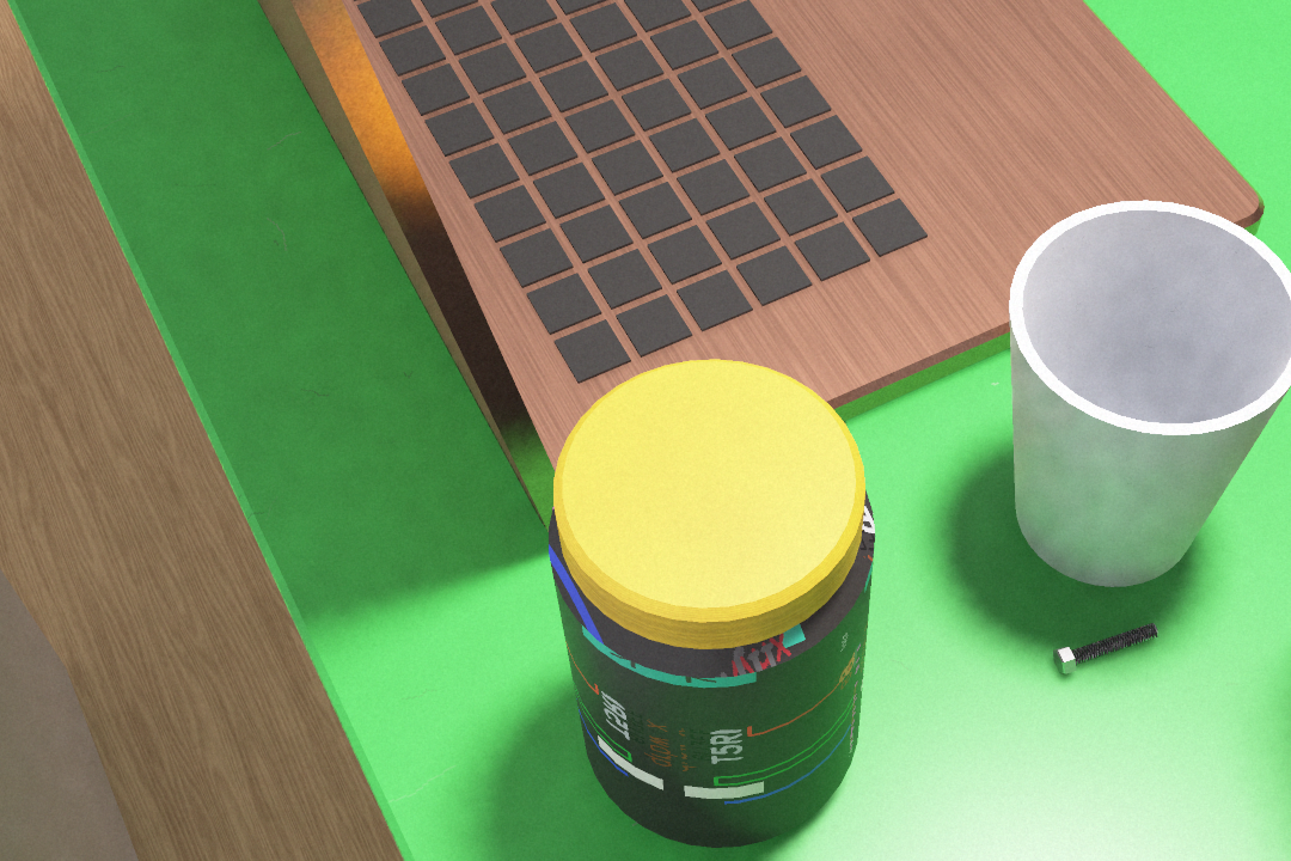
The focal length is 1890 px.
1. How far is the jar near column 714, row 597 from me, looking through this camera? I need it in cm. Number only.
36.4
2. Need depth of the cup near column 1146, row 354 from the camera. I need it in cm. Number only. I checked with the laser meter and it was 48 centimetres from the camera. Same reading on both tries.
48
